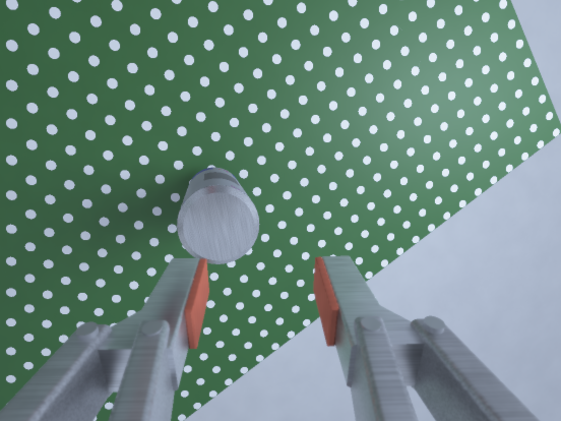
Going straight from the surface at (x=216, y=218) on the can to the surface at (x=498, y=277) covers 174 cm.
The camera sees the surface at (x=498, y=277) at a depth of 158 cm.
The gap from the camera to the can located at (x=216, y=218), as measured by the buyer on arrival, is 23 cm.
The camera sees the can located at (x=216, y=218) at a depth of 23 cm.
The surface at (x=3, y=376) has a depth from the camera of 36 cm.
